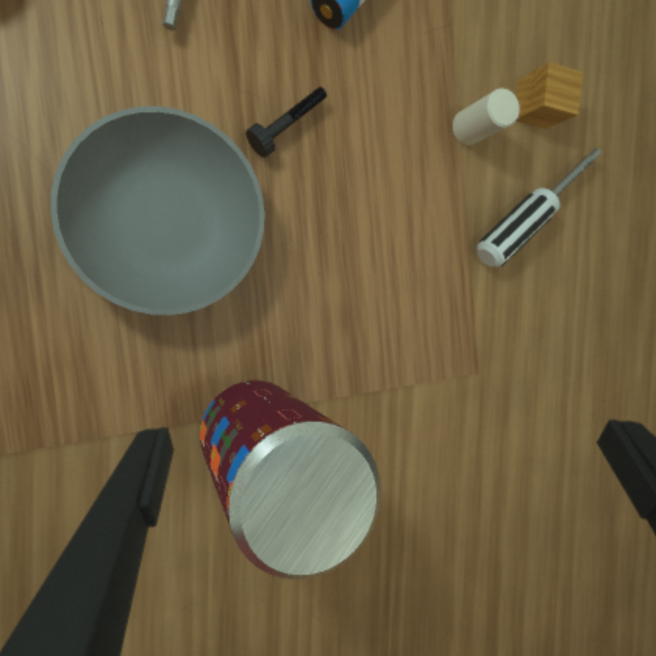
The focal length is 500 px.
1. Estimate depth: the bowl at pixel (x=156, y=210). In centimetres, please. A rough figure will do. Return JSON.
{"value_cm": 29}
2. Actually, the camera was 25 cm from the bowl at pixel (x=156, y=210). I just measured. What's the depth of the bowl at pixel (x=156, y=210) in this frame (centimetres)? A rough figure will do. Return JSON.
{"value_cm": 25}
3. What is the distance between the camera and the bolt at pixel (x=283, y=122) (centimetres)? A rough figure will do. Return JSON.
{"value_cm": 26}
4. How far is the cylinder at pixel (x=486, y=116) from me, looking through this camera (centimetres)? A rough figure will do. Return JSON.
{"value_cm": 28}
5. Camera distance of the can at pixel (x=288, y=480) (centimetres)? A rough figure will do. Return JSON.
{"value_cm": 17}
